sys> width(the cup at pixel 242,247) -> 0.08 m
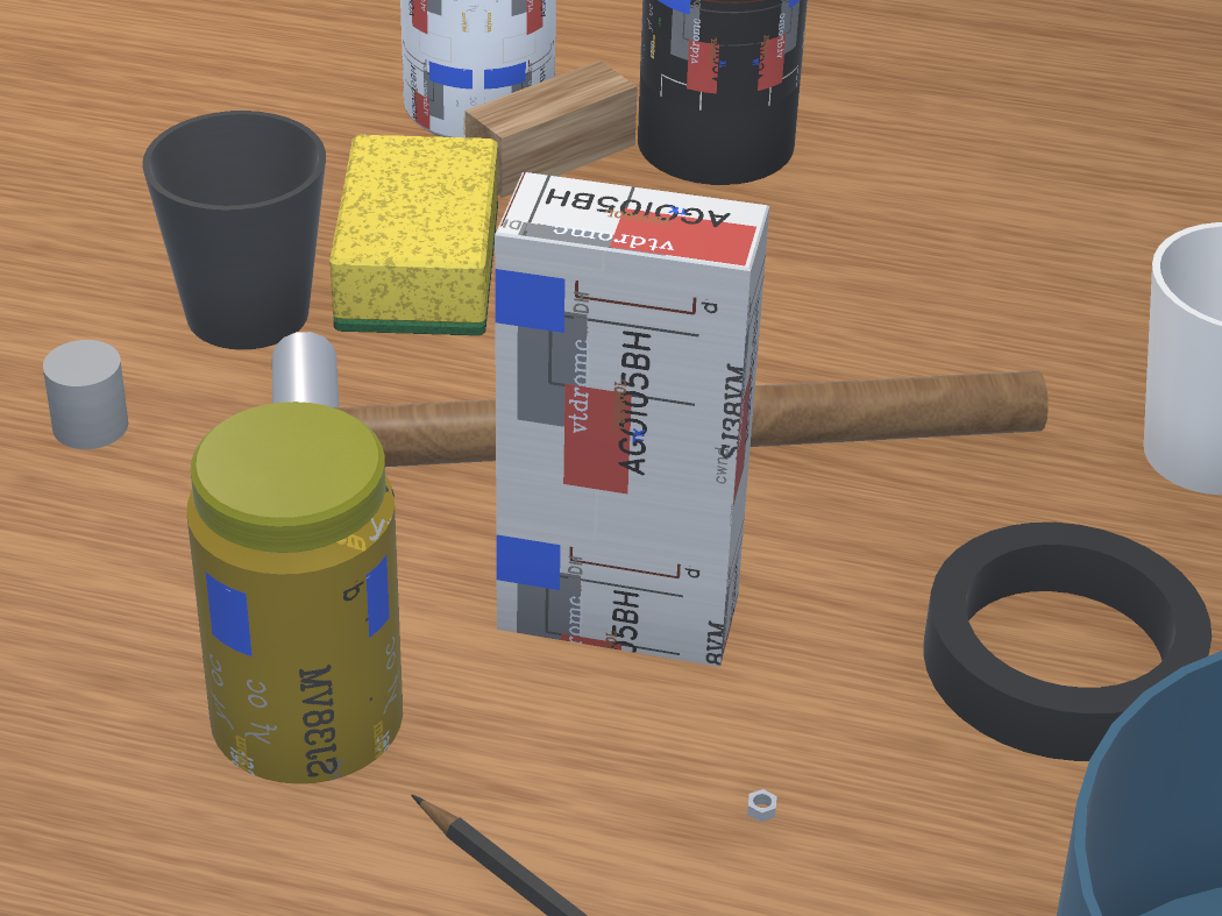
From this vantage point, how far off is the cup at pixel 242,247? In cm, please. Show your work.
Actual size = 8.0 cm (given)
Opposite edges: (167, 250), (320, 206)
Size in the image = √((320 − 167)² + (250 − 206)²) = 159 px
Focal length ≈ 2440 px
Depth = focal length × actual size / size in the image = 2440 × 8.0 / 159 = 122.8 cm
